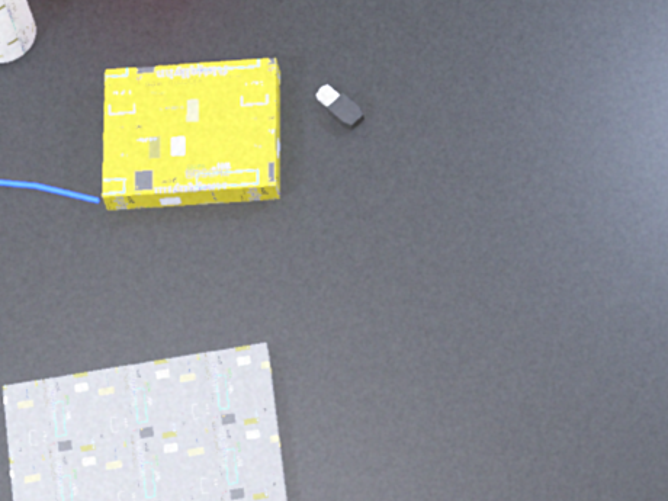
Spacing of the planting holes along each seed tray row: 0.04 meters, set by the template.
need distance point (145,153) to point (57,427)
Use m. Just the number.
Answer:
0.24
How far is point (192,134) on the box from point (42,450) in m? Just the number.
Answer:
0.28
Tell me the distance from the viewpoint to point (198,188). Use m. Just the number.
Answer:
3.5
